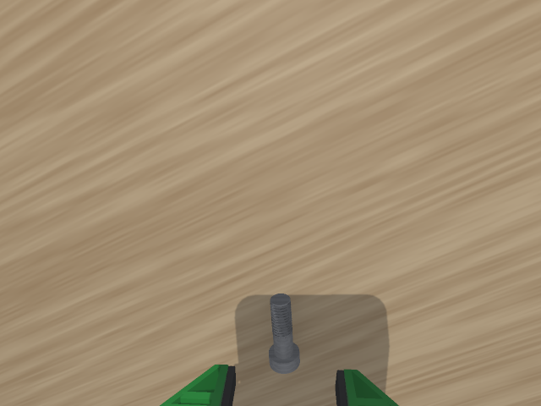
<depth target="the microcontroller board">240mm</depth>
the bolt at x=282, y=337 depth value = 118mm
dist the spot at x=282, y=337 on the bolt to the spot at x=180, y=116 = 67mm
